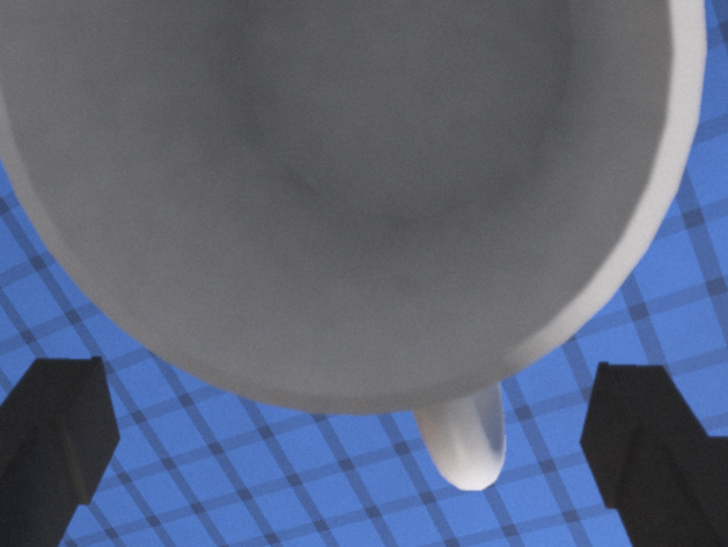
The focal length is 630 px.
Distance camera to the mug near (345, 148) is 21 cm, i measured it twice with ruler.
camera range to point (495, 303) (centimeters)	13
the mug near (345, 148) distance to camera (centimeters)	21
